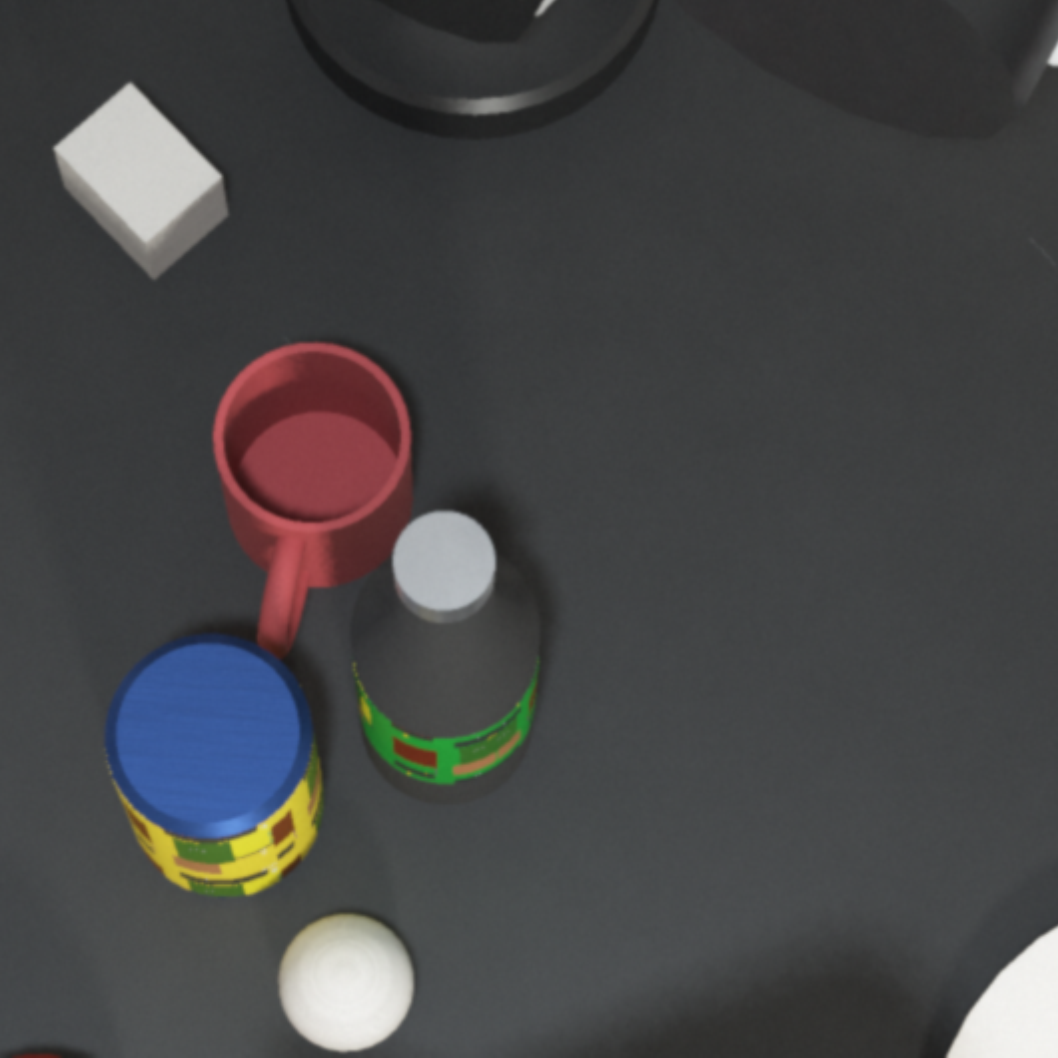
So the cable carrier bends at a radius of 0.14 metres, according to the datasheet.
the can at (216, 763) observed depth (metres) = 1.35
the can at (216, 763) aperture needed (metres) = 0.06
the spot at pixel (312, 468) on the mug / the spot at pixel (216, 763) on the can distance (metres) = 0.18
